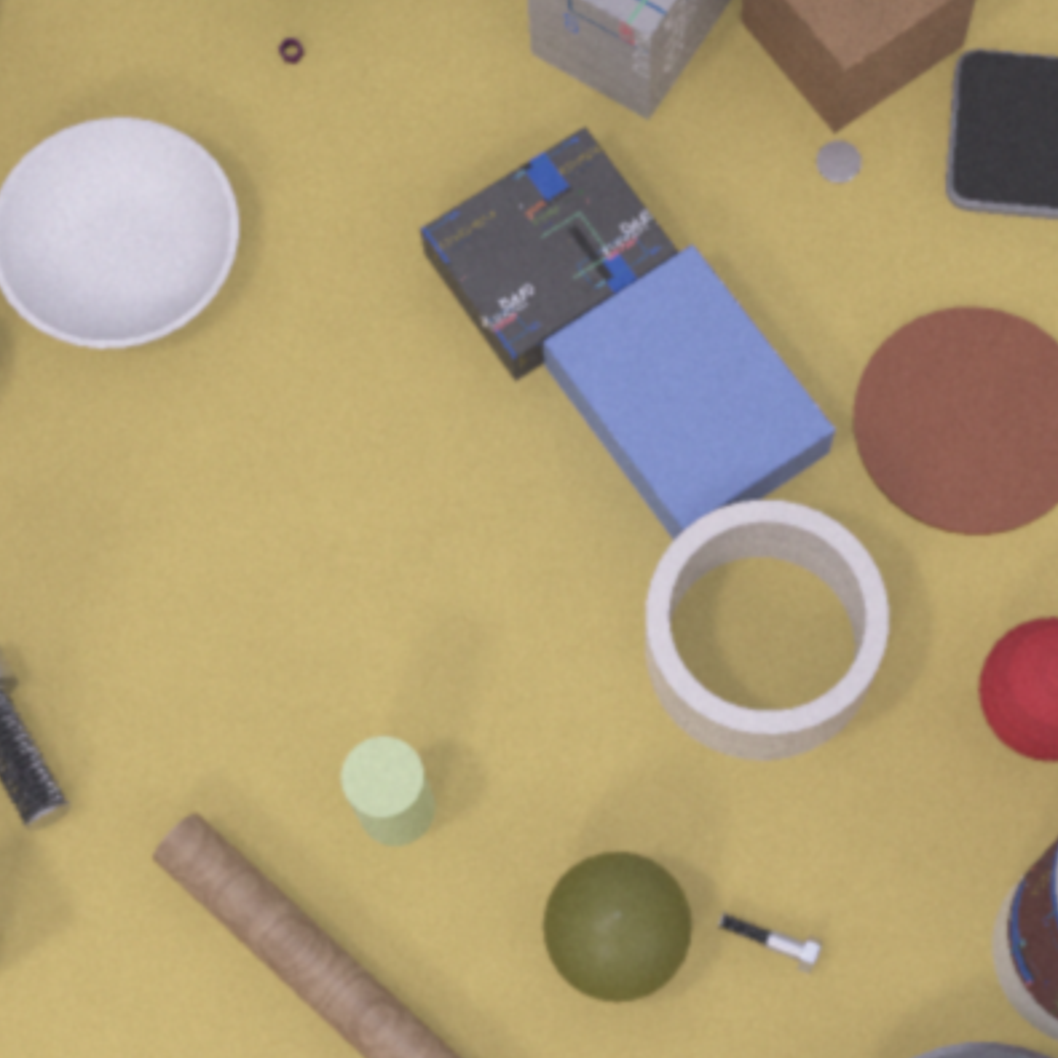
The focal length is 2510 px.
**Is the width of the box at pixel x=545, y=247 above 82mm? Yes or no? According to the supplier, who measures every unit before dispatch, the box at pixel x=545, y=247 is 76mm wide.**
no

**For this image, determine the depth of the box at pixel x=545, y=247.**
~907mm

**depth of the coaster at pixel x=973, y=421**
~911mm

